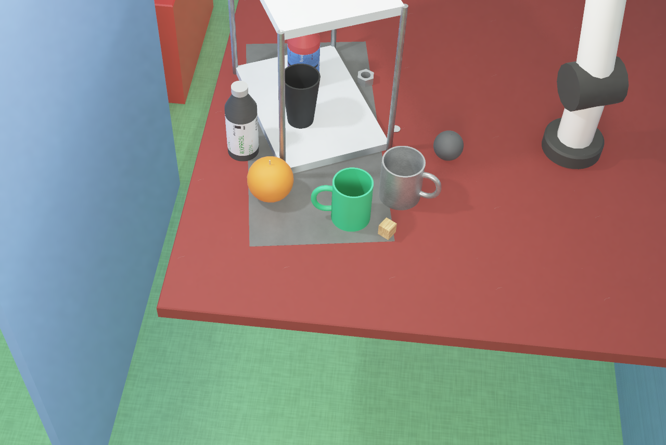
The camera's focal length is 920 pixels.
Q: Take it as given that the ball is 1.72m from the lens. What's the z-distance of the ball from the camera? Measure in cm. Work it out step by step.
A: Depth ≈ 172.0 cm (given)
Answer: 172.0 cm
